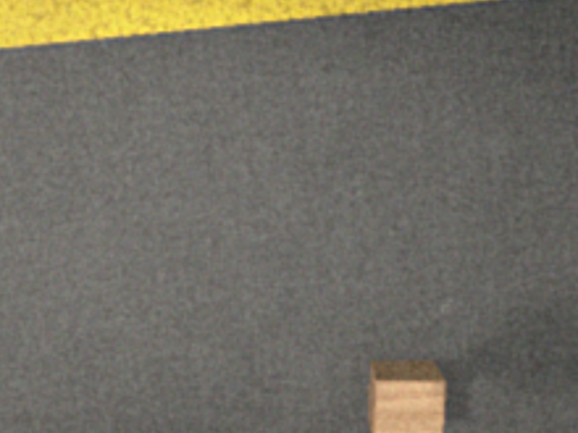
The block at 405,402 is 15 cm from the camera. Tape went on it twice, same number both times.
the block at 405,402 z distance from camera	15 cm
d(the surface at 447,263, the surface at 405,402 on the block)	4.2 cm
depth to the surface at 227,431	17.3 cm
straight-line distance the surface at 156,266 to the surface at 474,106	9.9 cm
